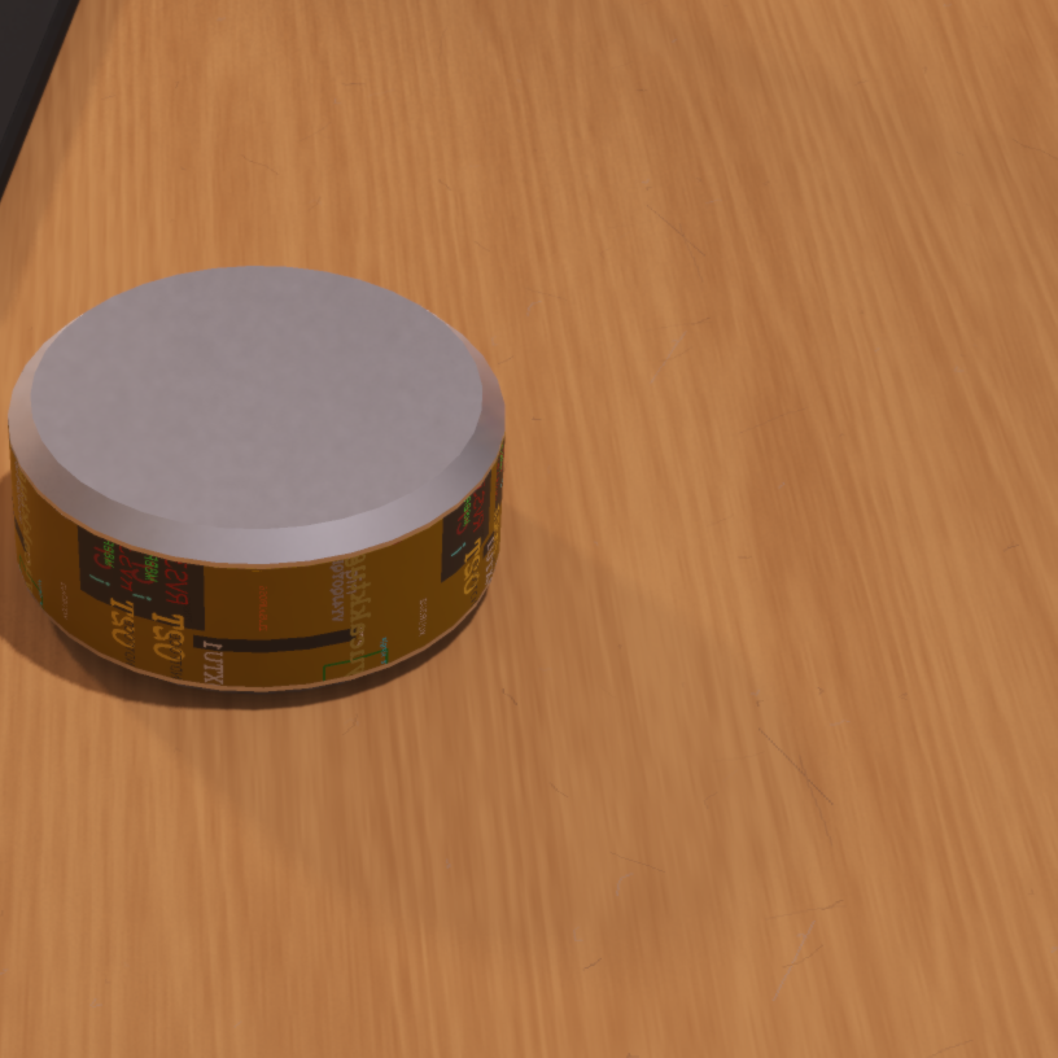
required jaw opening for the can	3.2 inches
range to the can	22.1 inches
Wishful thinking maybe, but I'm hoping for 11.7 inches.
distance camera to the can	22.1 inches
